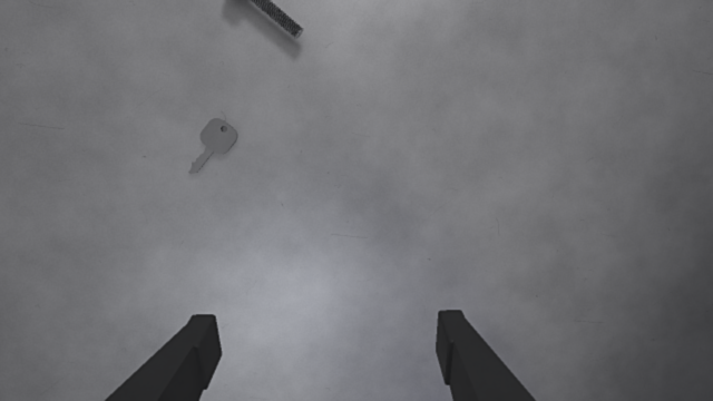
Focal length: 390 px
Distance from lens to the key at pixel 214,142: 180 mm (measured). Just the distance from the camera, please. 180 mm
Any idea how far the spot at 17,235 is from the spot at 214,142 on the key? Roughly 101 mm
